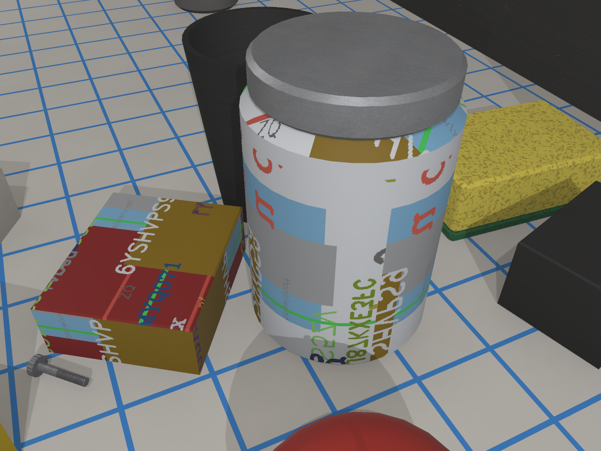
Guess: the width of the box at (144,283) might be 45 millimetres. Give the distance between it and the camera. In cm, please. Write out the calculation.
Physical size ≈ 7.8 cm
Edge pixels: (60, 266), (229, 292)
Size in the image = √((229 − 60)² + (292 − 266)²) = 171 px
Focal length ≈ 560 px
Distance = focal length × physical size ÷ size in the image = 560 × 7.8 ÷ 171 = 25.5 cm
